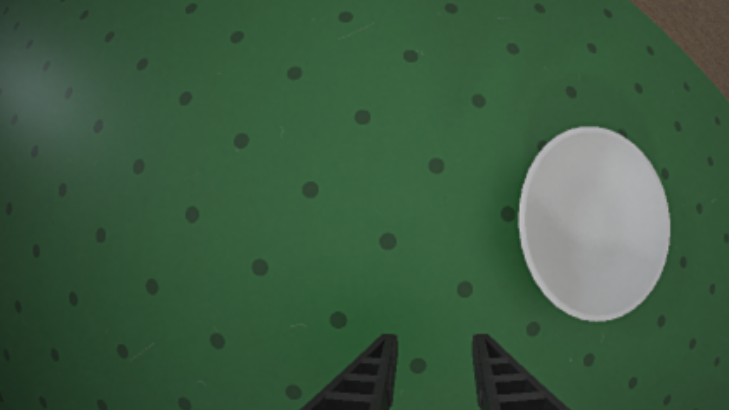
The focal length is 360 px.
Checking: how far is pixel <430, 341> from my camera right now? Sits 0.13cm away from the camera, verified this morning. 0.13cm can't be right. It looks like about 16.9cm.
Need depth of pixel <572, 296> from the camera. 16.1cm
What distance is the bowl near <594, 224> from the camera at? 17.4cm
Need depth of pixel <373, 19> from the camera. 19.1cm
